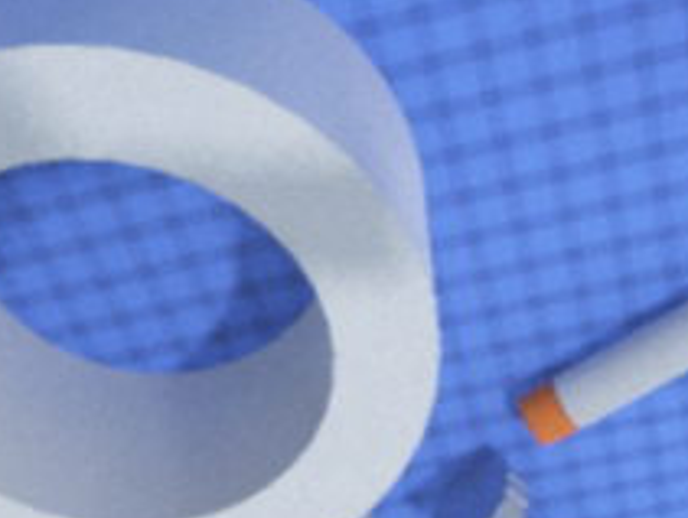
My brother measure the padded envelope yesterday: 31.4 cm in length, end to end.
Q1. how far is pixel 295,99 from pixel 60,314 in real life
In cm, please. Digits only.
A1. 9.6

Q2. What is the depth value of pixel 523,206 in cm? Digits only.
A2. 24.6

